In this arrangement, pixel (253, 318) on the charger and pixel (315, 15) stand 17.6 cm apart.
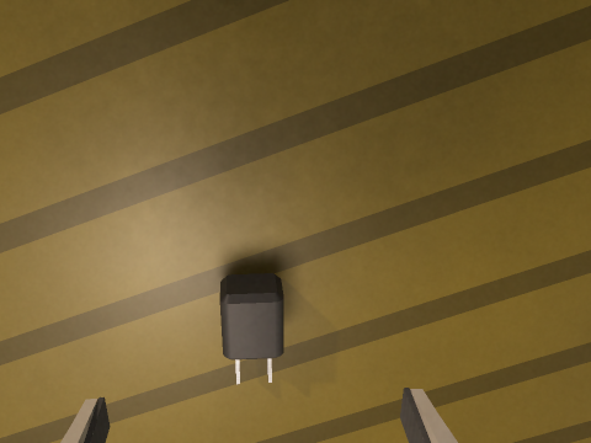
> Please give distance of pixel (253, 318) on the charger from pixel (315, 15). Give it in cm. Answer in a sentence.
Measured point to point, pixel (253, 318) on the charger and pixel (315, 15) are 17.6 cm apart.
